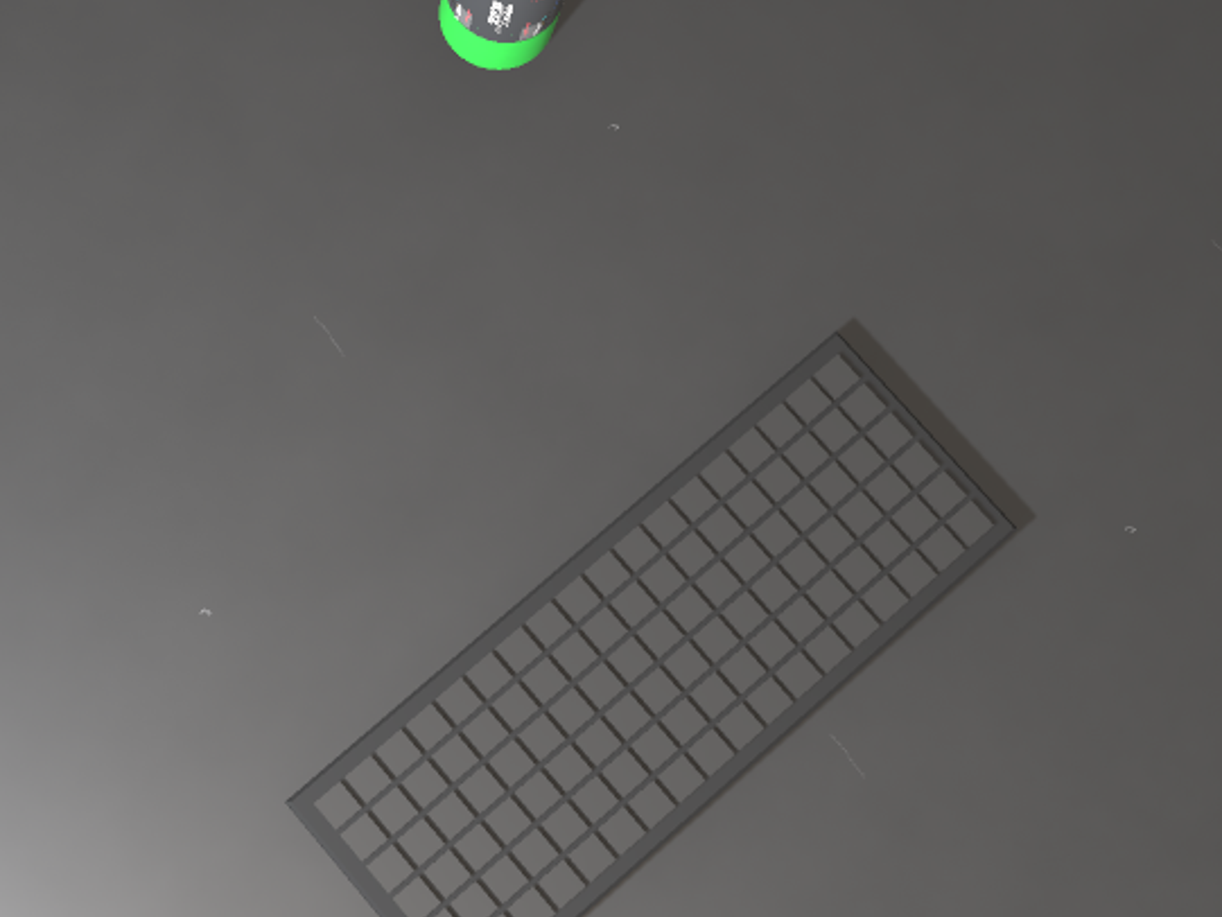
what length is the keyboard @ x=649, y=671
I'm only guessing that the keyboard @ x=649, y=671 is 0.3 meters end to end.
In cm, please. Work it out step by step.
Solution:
Depth ≈ 120.4 cm
Opposite edges: (375, 911), (923, 426)
Size in the image = √((923 − 375)² + (911 − 426)²) = 732 px
Focal length ≈ 2510 px
Real size = depth × size in the image / focal length = 120.4 × 732 / 2510 = 35.1 cm
